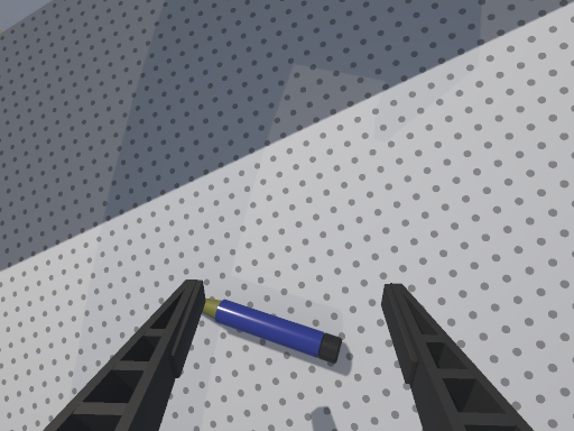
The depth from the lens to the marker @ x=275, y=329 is 20.3 centimetres.
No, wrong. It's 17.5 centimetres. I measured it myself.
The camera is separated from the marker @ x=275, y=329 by 17.5 centimetres.
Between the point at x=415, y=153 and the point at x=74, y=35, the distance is 26.1 centimetres.
